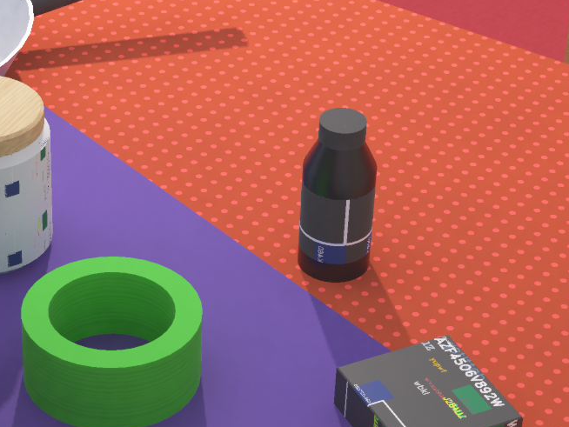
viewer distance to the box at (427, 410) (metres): 1.22
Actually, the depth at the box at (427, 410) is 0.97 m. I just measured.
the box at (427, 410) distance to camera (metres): 0.97
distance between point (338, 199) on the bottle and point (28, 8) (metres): 0.27
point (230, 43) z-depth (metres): 1.28
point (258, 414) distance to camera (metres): 1
